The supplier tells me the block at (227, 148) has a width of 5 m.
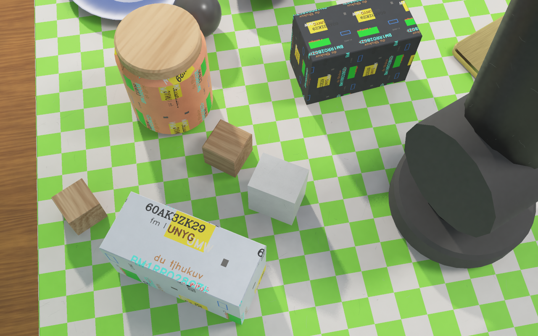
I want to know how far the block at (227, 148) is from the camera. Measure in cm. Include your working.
5 m can't be right, so I'll go by the picture.
Real size ≈ 4.7 cm
Endpoints: (208, 138), (247, 157)
Size in the image = √((247 − 208)² + (157 − 138)²) = 43 px
Focal length ≈ 590 px
Depth = focal length × real size ÷ size in the image = 590 × 4.7 ÷ 43 = 64.5 cm
